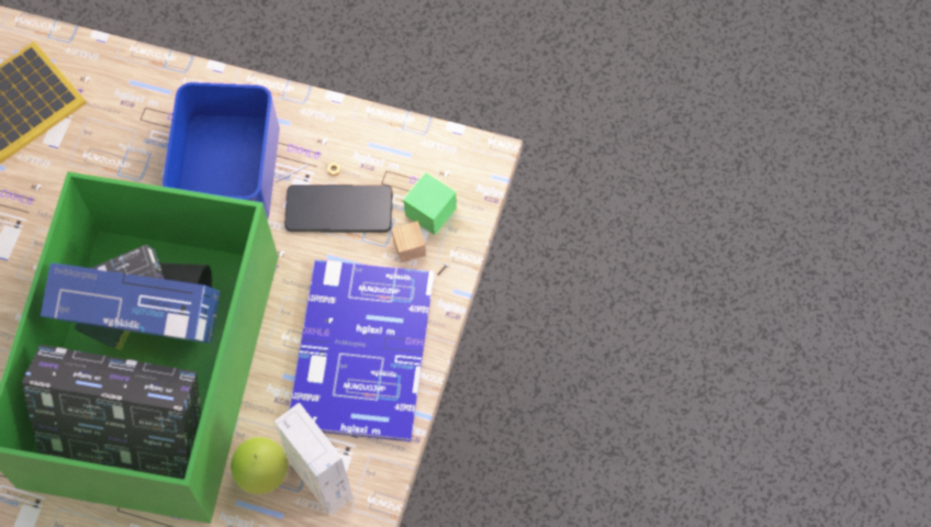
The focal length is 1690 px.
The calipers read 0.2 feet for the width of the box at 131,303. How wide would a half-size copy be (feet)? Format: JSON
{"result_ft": 0.1}

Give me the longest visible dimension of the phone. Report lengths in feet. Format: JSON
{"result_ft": 0.4}

